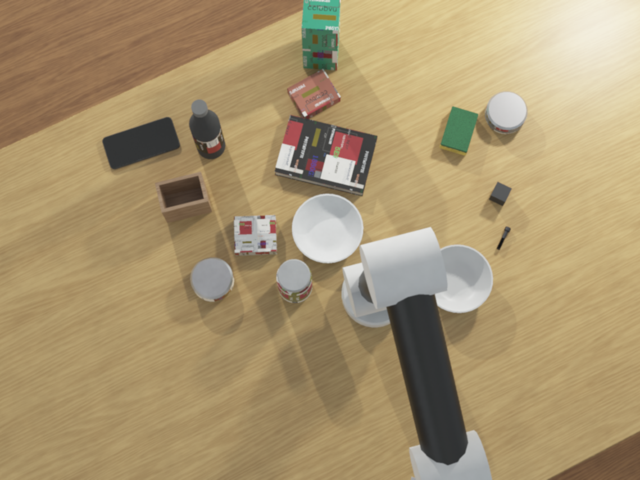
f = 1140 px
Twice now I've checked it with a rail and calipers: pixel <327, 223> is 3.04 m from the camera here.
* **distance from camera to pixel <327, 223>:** 3.04 m
